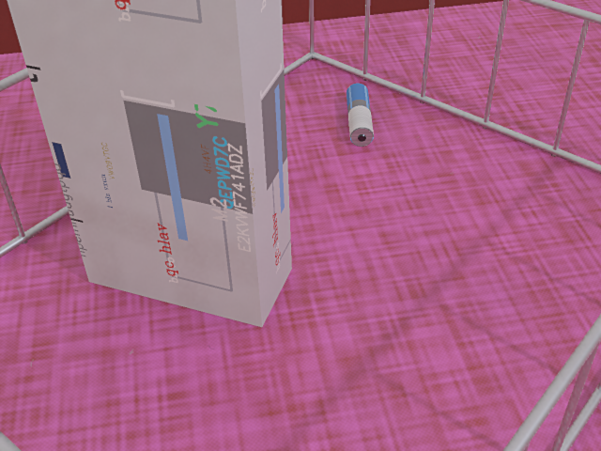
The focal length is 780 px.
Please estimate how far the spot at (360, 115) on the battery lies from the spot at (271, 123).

16.4 centimeters

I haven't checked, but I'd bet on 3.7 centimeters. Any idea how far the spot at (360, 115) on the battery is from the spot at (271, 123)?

16.4 centimeters

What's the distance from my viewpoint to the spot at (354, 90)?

49.4 centimeters

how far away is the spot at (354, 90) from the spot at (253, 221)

19.9 centimeters

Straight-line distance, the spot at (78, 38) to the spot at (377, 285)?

18.4 centimeters

